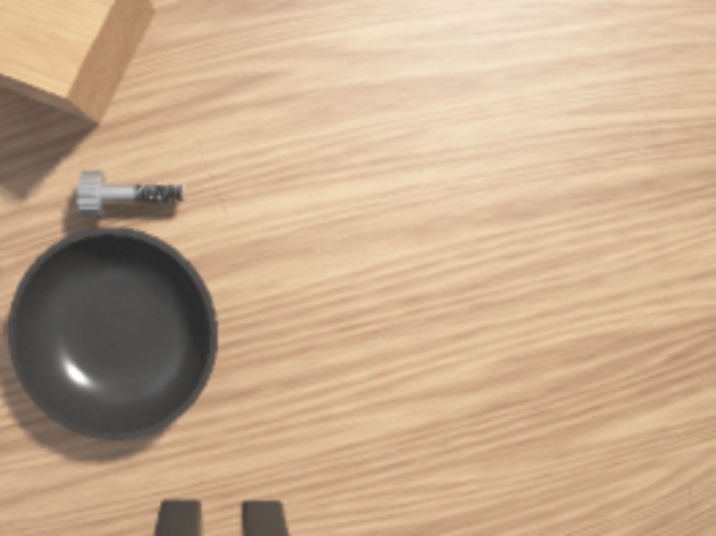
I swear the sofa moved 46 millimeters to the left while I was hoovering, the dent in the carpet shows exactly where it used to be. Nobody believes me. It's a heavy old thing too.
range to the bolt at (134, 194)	252 millimeters
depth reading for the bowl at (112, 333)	261 millimeters
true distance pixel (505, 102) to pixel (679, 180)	96 millimeters
